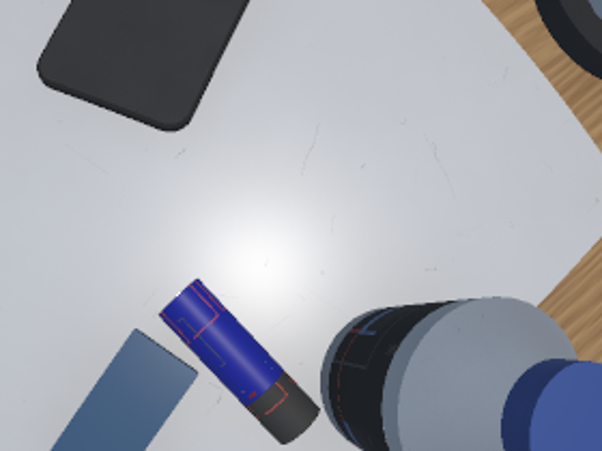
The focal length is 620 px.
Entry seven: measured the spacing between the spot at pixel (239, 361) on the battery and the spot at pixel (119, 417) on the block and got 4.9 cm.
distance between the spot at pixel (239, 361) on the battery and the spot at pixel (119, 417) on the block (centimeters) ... 4.9
